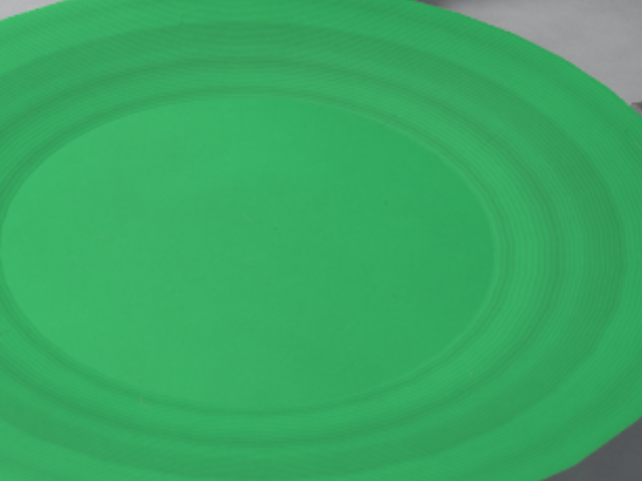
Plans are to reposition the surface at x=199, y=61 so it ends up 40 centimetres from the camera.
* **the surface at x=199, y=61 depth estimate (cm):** 37.8
